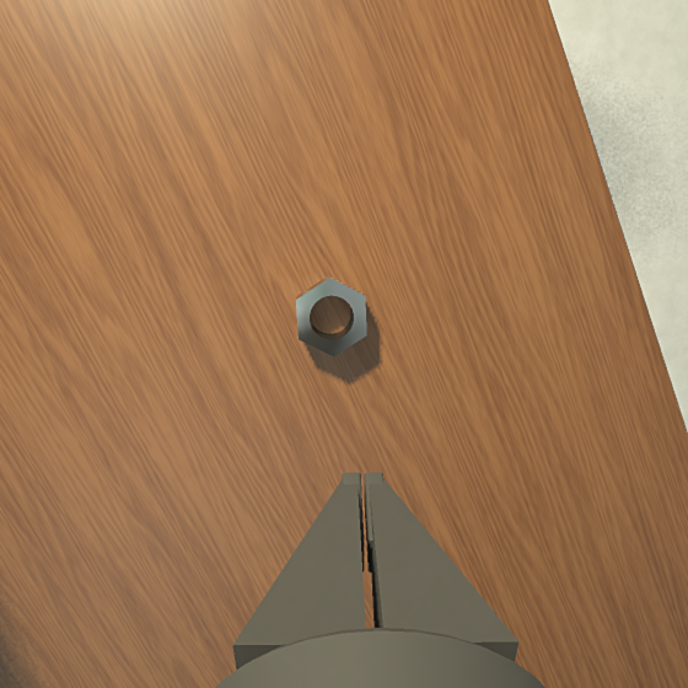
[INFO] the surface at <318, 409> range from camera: 33.1 centimetres
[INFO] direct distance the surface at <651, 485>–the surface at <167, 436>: 31.3 centimetres
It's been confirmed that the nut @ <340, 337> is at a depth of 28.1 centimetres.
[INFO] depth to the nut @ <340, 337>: 28.1 centimetres
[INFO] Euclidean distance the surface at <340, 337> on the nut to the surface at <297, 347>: 3 centimetres
